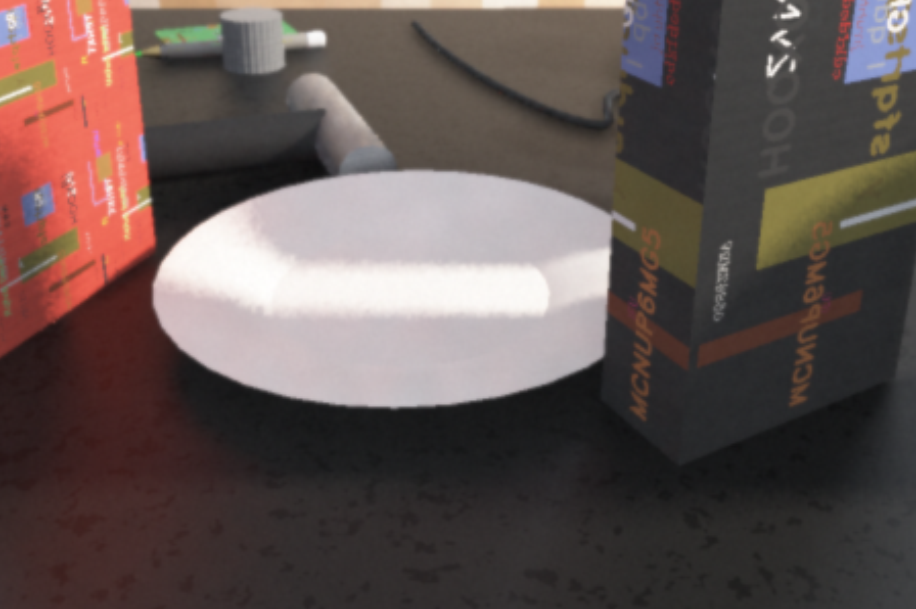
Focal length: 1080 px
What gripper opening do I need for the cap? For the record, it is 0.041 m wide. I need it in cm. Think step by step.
True span = 4.1 cm, as given
So the width is 4.1 cm.
